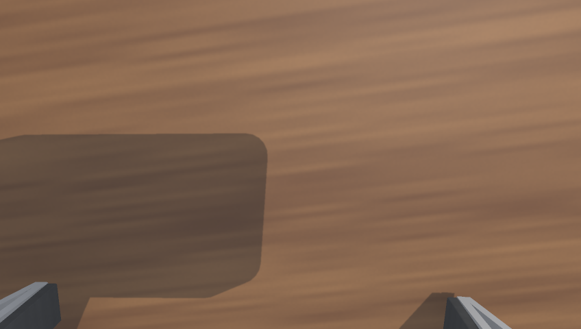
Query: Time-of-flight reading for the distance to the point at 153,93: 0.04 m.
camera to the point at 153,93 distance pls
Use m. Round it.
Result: 0.04
